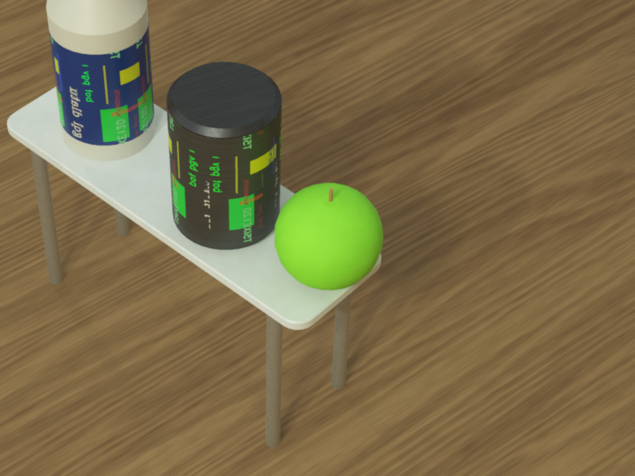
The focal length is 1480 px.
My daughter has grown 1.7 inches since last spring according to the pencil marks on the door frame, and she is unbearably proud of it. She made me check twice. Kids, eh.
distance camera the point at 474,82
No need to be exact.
54 inches

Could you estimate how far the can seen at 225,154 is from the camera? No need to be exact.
37 inches

